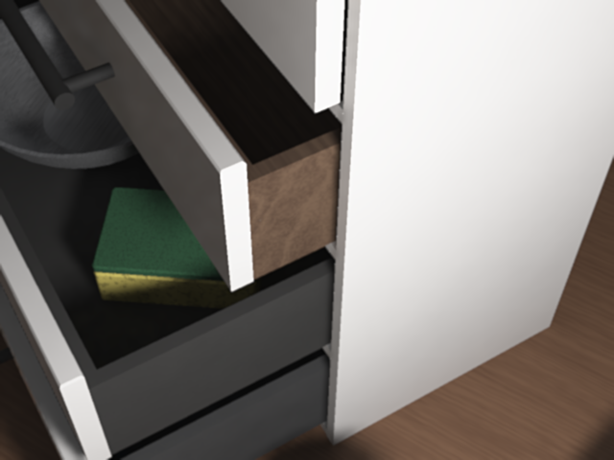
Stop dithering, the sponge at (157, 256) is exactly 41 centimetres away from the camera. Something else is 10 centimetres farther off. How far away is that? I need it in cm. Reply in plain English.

It works out to 51 centimetres.

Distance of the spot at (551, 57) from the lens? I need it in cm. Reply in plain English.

Along the camera's viewing axis, the spot at (551, 57) is 33 centimetres out.

